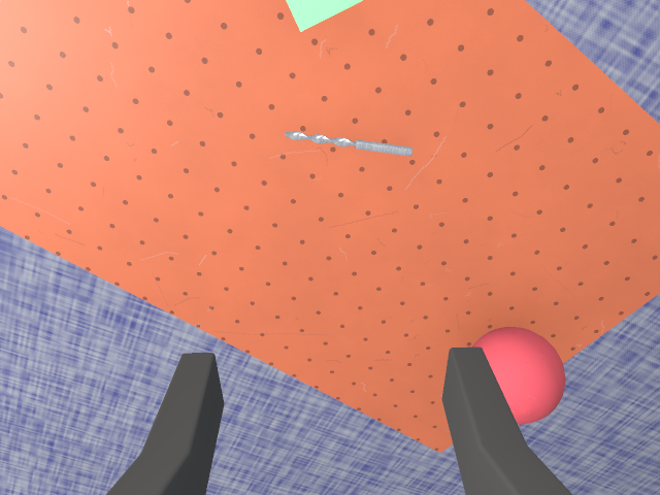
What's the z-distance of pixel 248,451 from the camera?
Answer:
Approximately 46.9 cm.
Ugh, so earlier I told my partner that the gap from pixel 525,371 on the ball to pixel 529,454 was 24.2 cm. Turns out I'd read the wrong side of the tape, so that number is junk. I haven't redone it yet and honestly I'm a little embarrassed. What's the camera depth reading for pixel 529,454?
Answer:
Approximately 10.4 cm.
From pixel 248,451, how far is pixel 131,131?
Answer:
Approximately 30.8 cm.
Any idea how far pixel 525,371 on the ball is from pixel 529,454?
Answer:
Approximately 24.3 cm.
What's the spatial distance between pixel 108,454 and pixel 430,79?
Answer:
Approximately 43.6 cm.
